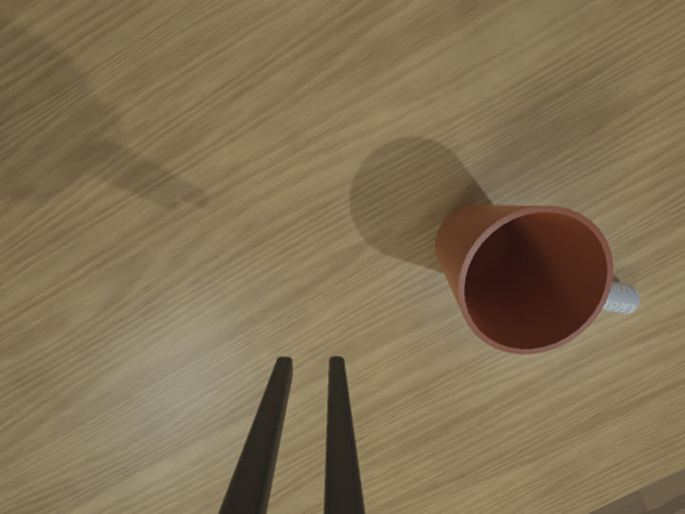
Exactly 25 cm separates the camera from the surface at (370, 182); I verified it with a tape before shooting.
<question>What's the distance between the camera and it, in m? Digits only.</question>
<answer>0.25</answer>
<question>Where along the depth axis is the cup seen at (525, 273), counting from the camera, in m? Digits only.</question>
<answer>0.239</answer>
